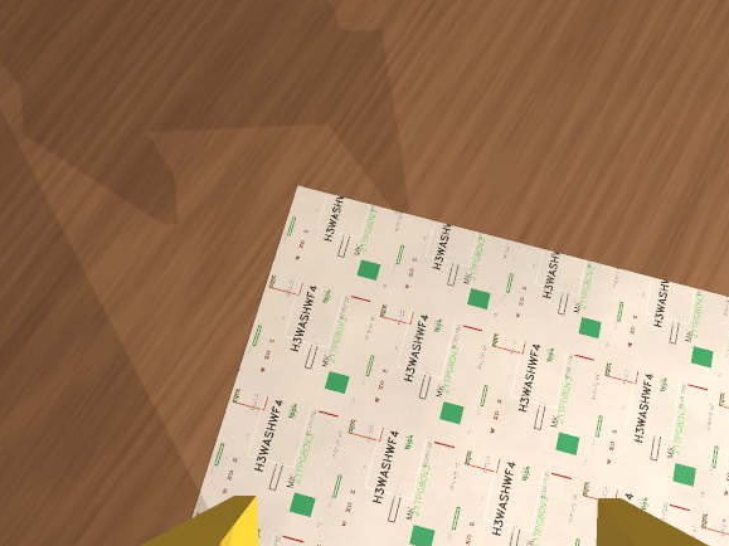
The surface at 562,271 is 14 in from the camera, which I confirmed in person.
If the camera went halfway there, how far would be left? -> 7 in
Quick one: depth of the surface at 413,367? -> Roughly 13.8 in
